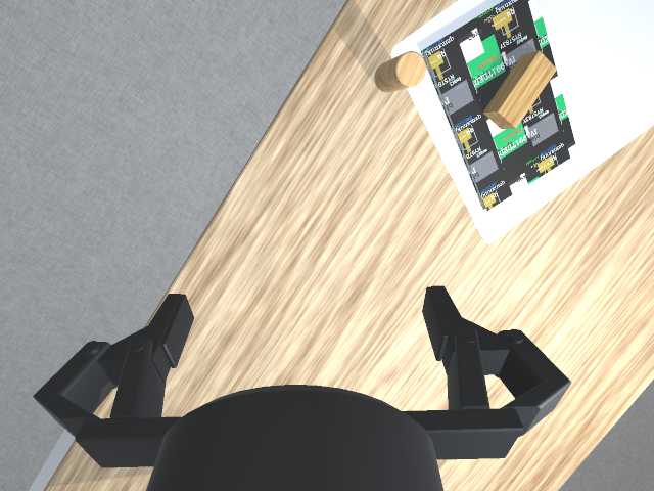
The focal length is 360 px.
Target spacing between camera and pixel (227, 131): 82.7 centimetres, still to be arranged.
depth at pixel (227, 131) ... 122.9 centimetres
